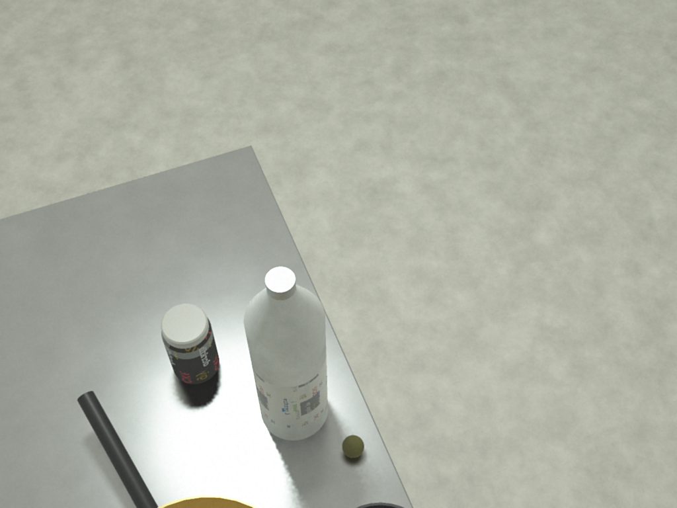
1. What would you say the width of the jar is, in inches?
roughly 2.3 inches
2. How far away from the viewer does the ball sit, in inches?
That's 42.1 inches.
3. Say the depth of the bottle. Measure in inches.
The bottle sits about 35.9 inches away.
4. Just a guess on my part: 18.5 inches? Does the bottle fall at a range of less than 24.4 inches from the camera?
no
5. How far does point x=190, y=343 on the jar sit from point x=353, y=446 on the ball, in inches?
Close to 9.3 inches.
